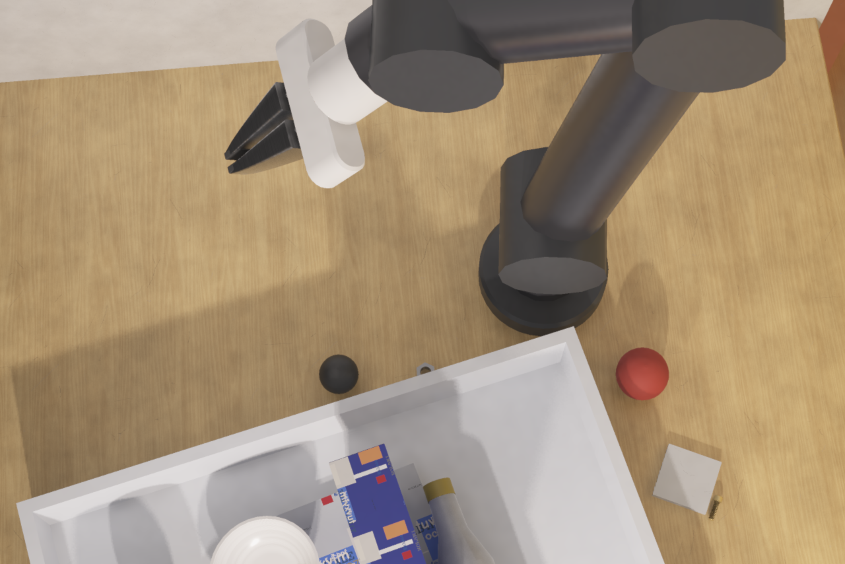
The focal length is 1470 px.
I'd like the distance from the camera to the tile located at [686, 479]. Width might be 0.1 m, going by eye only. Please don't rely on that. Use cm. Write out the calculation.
Actual span ≈ 5.9 cm
Edge pixels: (660, 470), (713, 488)
Span in the image = √((713 − 660)² + (488 − 470)²) = 56 px
Depth = focal length × actual span / span in the image = 1470 × 5.9 / 56 = 154.9 cm
